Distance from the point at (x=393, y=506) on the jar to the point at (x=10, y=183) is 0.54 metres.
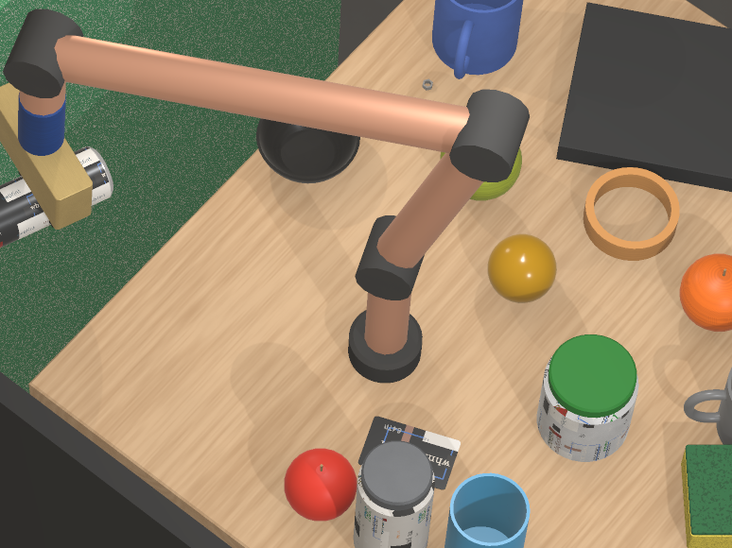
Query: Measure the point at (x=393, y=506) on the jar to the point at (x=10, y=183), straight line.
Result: 0.54 metres
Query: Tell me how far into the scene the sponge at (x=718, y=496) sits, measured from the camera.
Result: Around 3.22 metres
